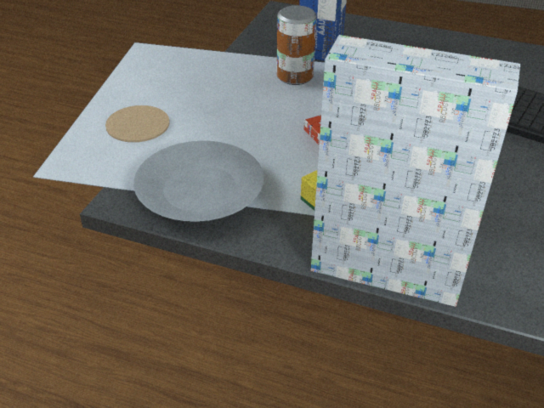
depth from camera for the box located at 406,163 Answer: approx. 70 centimetres
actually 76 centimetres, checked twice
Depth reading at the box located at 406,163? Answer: 76 centimetres
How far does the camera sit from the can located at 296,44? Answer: approx. 123.4 centimetres
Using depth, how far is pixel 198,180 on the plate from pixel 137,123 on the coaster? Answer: approx. 19.9 centimetres
